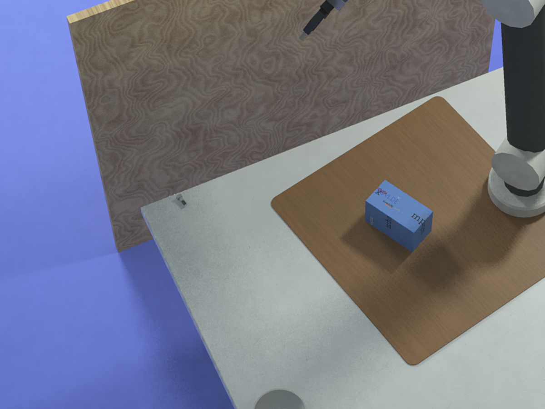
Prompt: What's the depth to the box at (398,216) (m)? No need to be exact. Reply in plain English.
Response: The camera sees the box at (398,216) at a depth of 3.3 meters.

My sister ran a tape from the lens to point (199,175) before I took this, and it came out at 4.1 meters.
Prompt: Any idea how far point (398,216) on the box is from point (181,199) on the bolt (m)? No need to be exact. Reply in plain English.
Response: Going straight from point (398,216) on the box to point (181,199) on the bolt covers 0.5 meters.

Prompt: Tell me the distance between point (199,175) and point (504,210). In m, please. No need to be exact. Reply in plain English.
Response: The distance from point (199,175) to point (504,210) is 0.9 meters.

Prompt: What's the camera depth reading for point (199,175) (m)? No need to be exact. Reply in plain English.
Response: The distance between the lens and point (199,175) is 4.1 meters.

